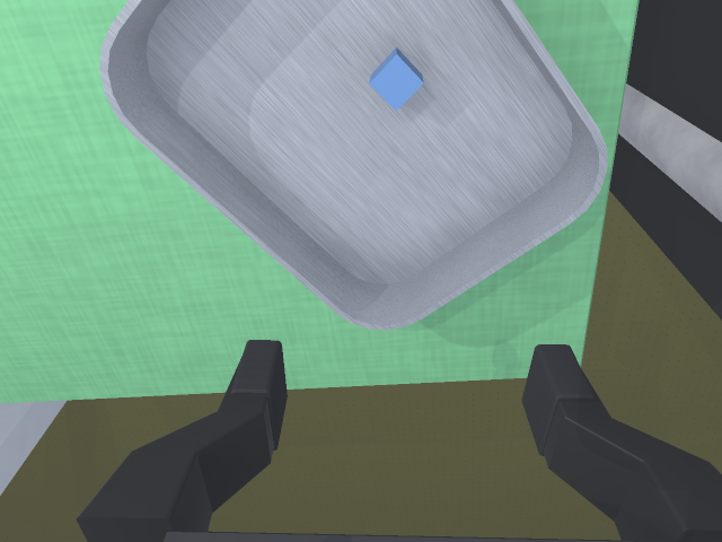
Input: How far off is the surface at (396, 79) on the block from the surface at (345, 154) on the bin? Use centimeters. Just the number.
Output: 7.4
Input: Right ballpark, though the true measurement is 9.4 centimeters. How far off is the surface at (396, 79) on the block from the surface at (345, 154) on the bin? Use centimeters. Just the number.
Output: 9.4
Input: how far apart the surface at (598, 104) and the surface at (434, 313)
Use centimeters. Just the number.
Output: 27.2
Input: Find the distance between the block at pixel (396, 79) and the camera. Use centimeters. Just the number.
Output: 41.3
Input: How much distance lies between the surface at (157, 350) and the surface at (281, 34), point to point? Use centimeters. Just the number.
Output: 41.7
